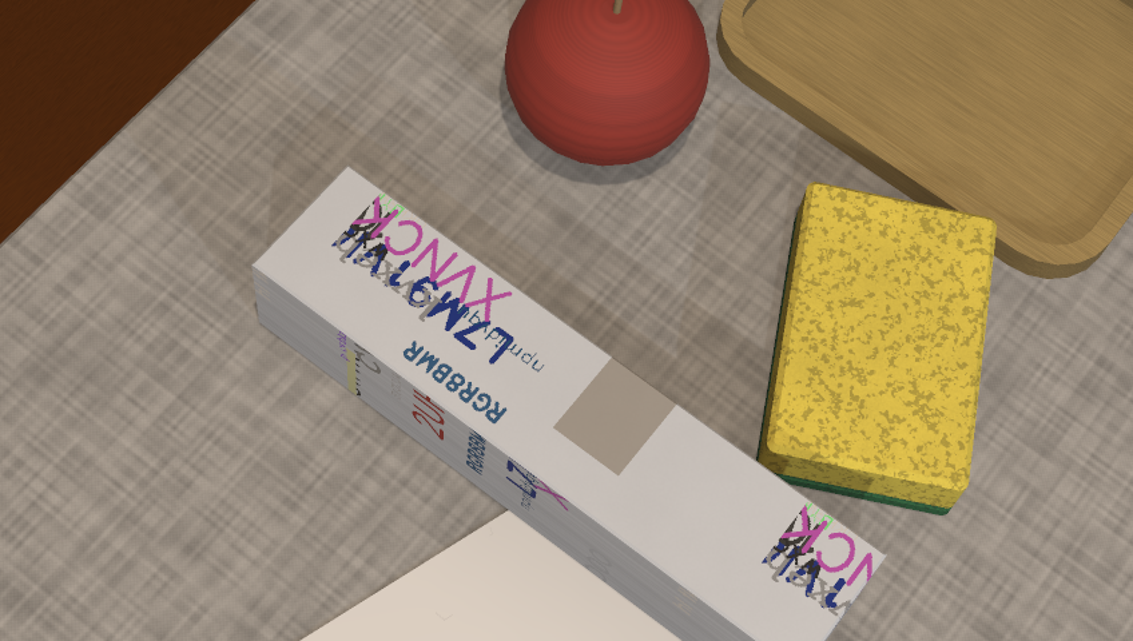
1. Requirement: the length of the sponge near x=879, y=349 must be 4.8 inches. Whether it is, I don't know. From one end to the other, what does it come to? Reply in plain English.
The overall length of the sponge near x=879, y=349 works out to 3.9 inches.
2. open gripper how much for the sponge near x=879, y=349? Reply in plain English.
The width across the sponge near x=879, y=349 works out to 2.6 inches.
